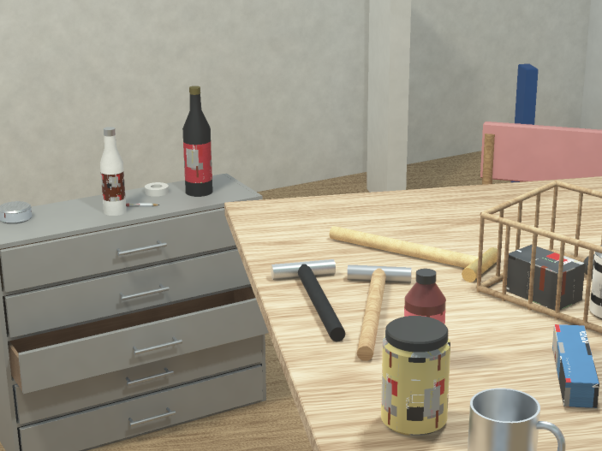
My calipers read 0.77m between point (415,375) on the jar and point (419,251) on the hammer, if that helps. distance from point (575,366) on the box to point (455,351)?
Straight line: 0.25m.
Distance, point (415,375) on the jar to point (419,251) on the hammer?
According to the information above, 0.77m.
